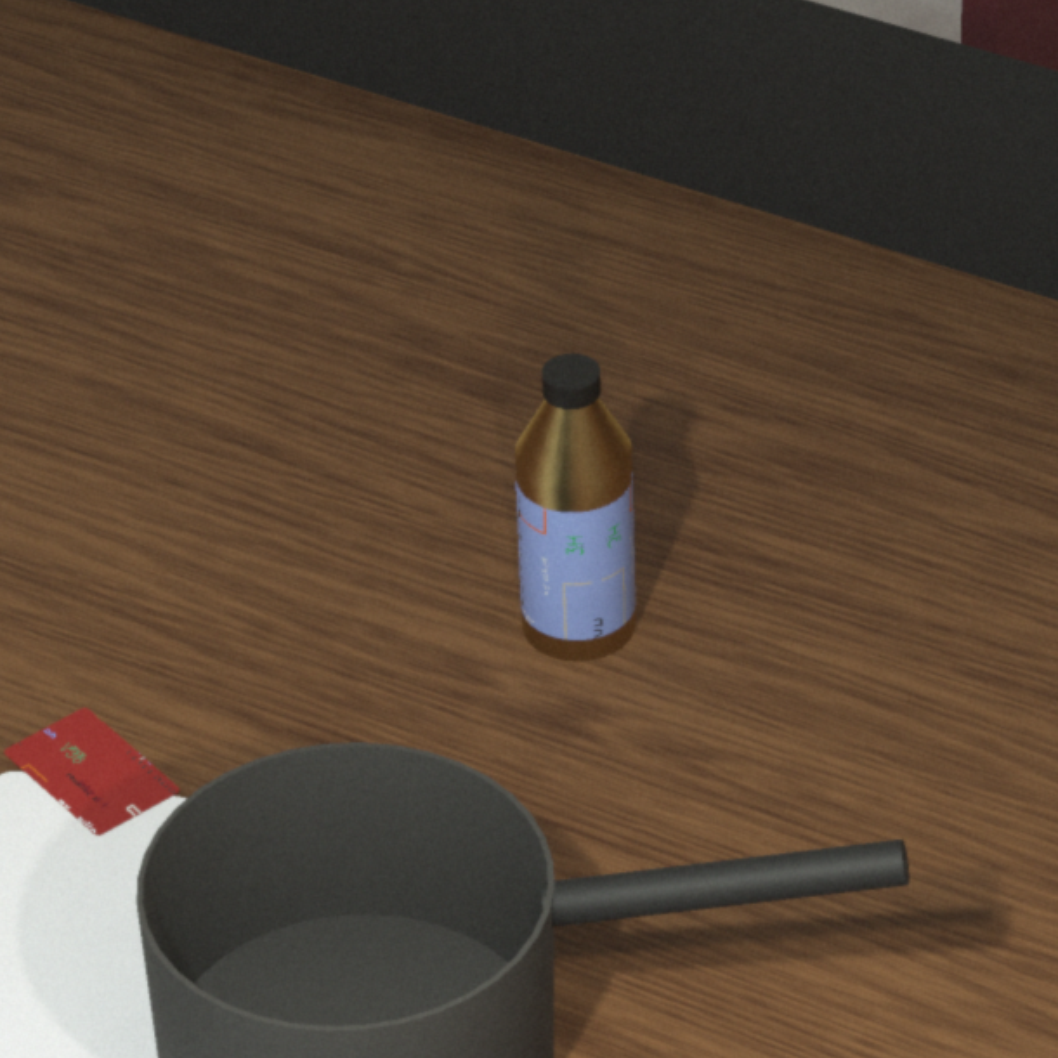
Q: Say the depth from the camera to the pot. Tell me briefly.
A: Close to 289 centimeters.
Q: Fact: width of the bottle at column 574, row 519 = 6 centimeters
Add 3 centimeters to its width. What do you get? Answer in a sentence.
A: Going by the figure you gave, it's 9 centimeters.
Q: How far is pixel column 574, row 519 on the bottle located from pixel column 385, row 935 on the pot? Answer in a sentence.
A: I get 25 centimeters.
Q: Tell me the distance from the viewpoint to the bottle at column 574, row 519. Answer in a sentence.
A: The camera is 302 centimeters from the bottle at column 574, row 519.
